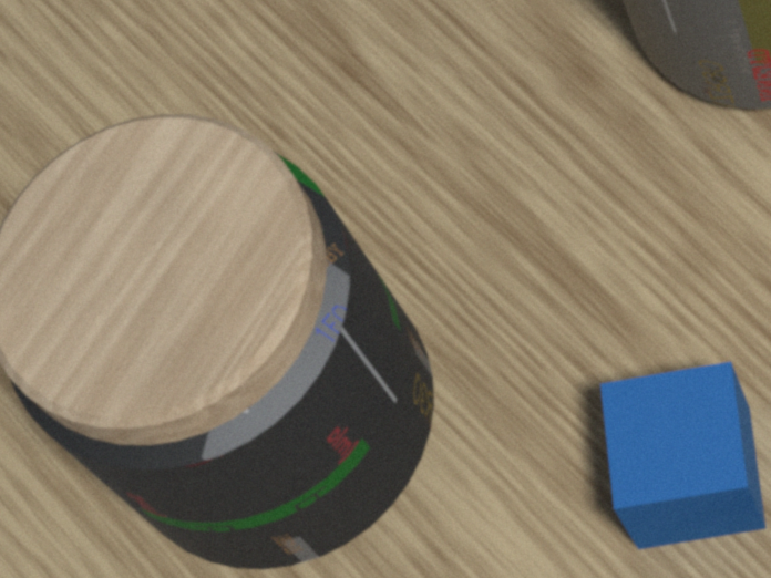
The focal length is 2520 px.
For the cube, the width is 3.5 centimetres.
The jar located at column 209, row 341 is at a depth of 55.5 centimetres.
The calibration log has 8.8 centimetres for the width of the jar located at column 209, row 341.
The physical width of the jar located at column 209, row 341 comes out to 8.8 centimetres.
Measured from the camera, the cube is 65.7 centimetres away.
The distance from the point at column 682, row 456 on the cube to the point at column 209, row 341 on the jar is 12.8 centimetres.
